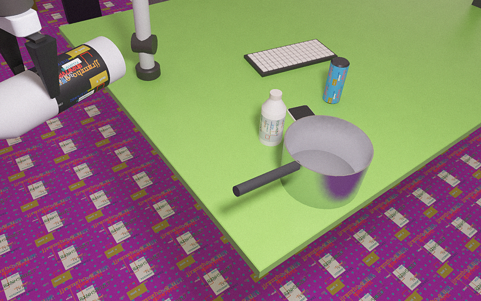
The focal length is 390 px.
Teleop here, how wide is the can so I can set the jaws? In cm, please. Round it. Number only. 5
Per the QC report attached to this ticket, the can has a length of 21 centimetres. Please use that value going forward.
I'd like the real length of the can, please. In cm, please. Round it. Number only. 21
